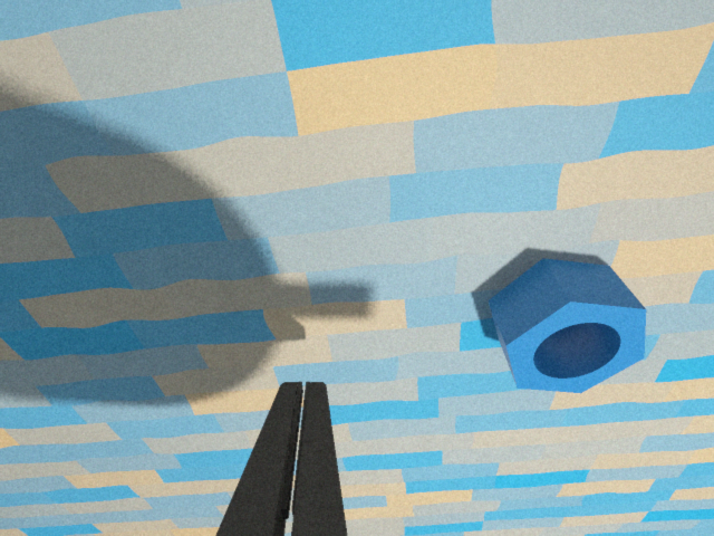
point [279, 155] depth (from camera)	3.5 inches
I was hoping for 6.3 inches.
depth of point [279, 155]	3.5 inches
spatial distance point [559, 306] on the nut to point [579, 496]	5.8 inches
